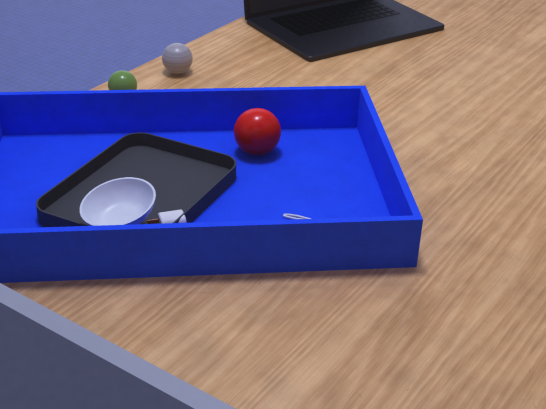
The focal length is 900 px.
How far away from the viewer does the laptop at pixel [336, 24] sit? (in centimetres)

186.7

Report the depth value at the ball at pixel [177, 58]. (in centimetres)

163.3

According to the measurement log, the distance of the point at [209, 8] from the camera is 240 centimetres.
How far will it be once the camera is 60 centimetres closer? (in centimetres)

180

